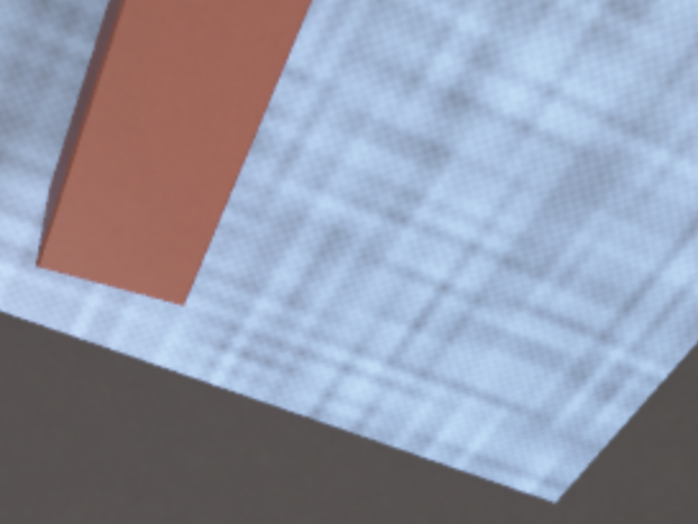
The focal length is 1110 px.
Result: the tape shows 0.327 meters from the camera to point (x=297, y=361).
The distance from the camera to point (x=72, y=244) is 0.25 meters.
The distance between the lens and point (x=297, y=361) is 0.327 meters.
